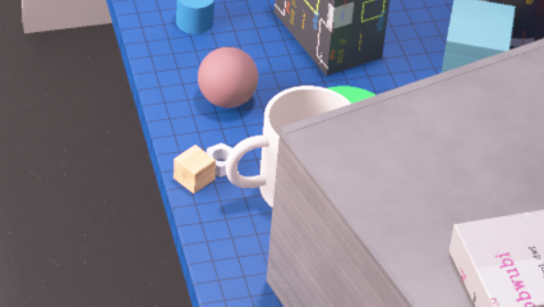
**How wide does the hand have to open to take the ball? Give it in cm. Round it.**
5 centimeters

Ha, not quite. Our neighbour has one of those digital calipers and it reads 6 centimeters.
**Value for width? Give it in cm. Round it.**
6 centimeters

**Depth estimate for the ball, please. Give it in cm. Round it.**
173 centimeters

